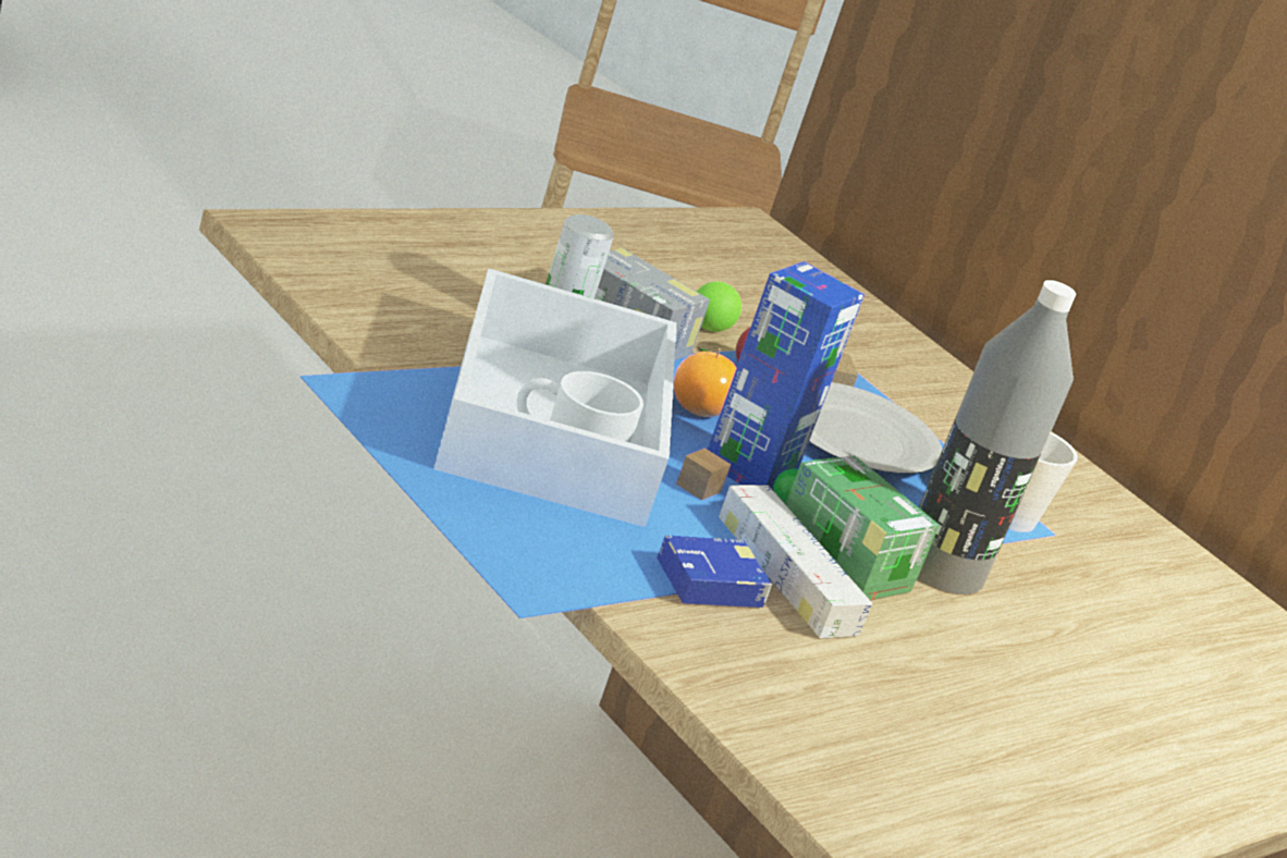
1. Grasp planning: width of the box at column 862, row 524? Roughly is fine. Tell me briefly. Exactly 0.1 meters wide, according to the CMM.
0.1 meters wide.
